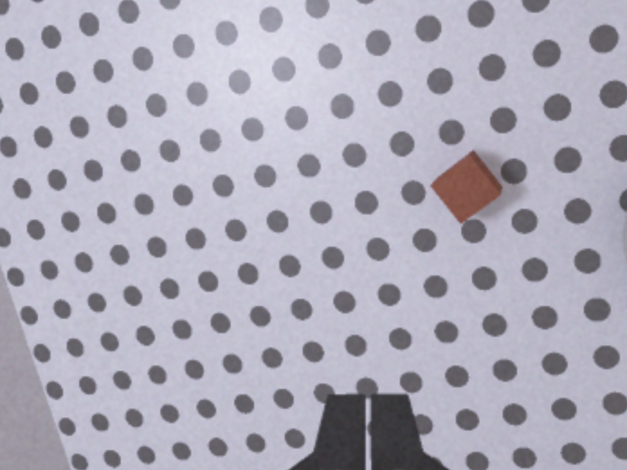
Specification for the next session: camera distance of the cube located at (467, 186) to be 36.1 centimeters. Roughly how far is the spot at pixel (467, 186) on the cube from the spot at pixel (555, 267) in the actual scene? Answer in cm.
7.3 centimeters
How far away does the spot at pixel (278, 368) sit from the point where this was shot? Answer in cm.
43.6 centimeters
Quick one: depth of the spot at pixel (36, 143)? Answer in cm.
45 centimeters
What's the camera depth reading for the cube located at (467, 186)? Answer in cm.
34.6 centimeters
